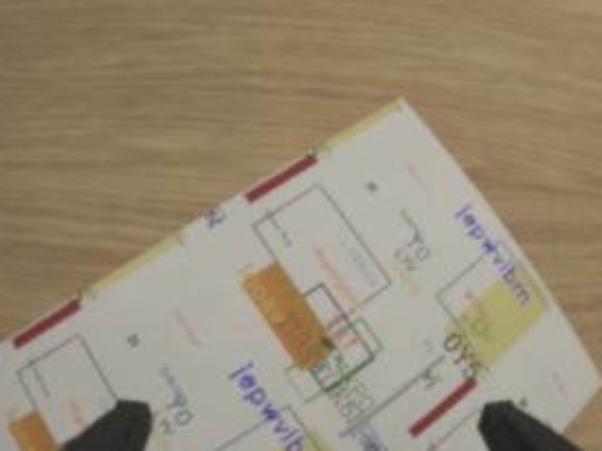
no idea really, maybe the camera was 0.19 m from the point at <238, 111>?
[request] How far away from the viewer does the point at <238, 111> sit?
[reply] 0.242 m
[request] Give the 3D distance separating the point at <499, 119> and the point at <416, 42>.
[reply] 0.072 m
